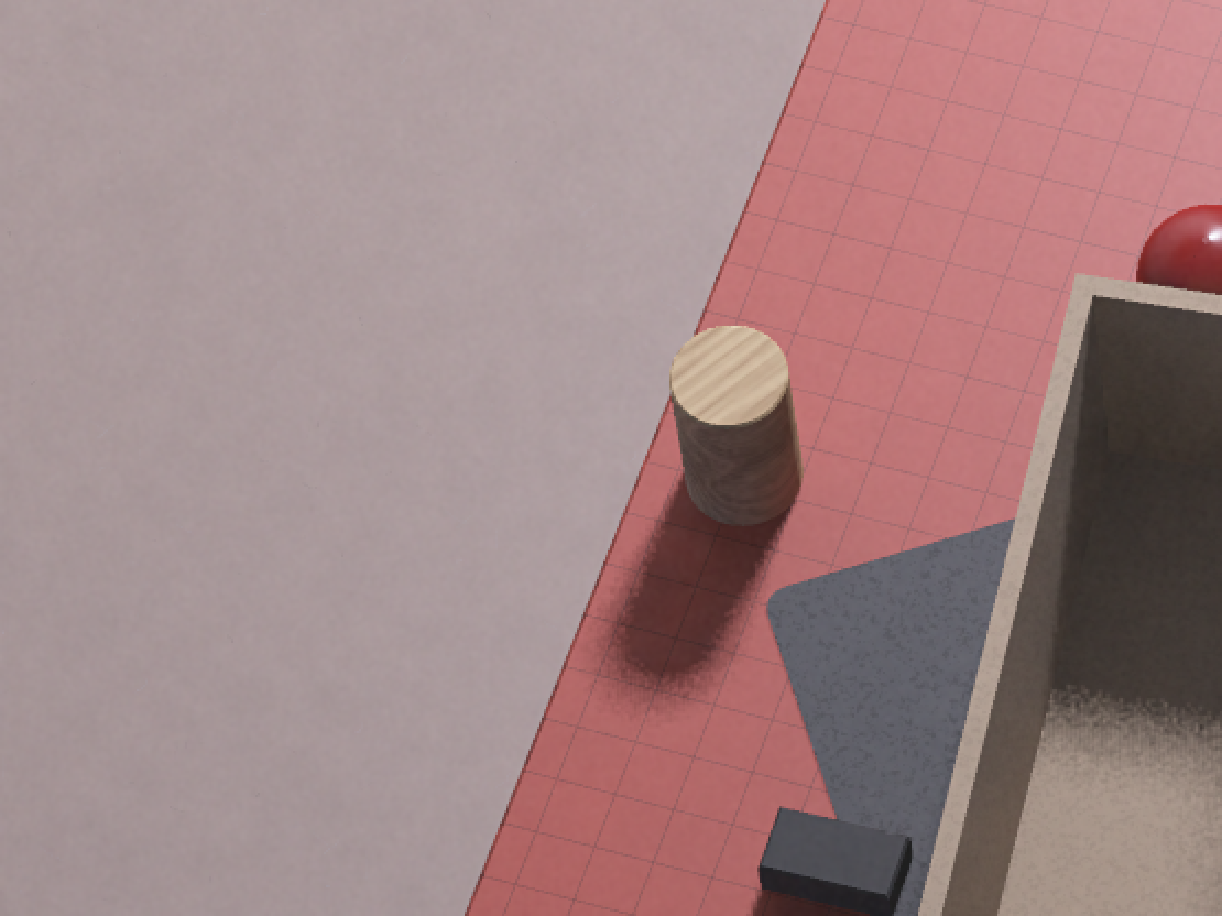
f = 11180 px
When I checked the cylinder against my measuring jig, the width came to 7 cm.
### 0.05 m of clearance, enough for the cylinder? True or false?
False

